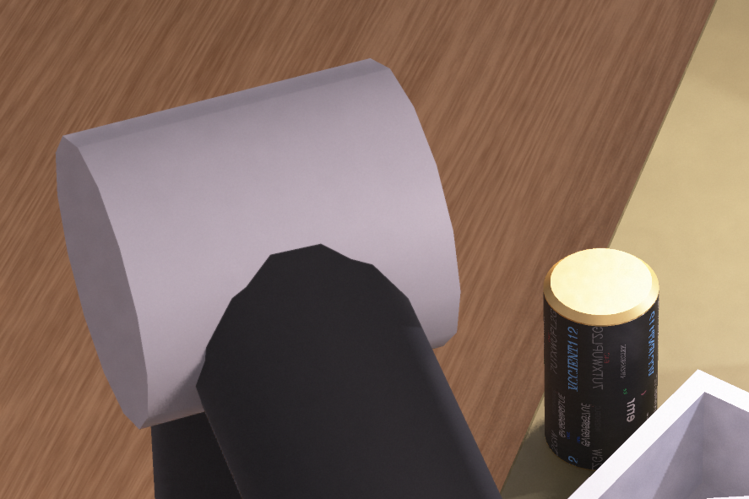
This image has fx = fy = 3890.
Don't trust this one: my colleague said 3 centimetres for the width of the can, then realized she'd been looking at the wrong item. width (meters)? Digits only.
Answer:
0.06
